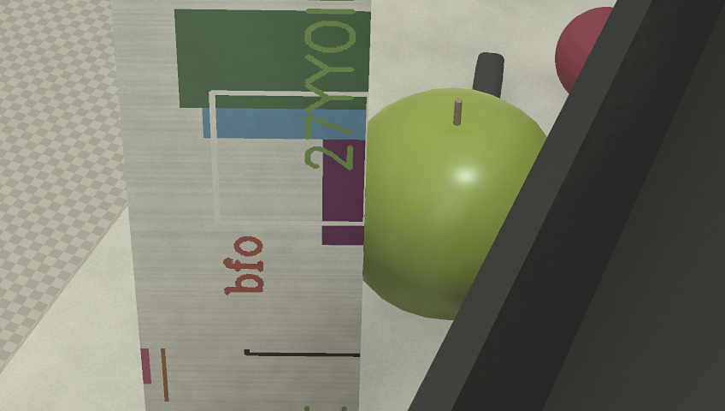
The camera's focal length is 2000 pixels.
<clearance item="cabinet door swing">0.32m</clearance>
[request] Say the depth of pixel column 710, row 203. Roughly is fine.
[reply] 0.74m
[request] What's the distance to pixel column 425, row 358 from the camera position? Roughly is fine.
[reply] 0.69m
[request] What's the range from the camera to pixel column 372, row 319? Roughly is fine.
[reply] 0.7m
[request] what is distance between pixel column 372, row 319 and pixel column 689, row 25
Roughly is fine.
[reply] 0.17m
